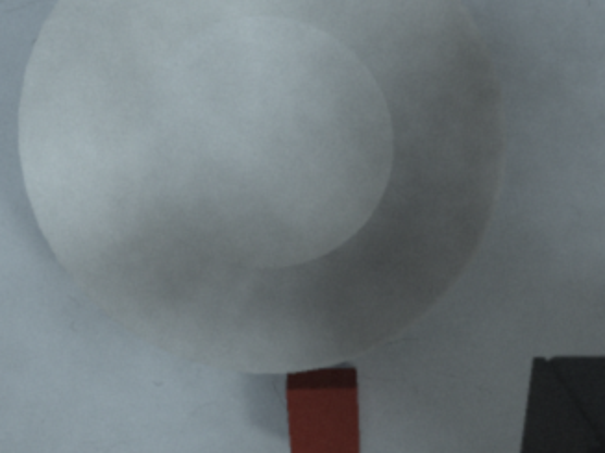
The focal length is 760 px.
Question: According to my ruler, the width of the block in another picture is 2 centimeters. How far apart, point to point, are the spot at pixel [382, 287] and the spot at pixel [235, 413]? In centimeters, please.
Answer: roughly 9.2 cm

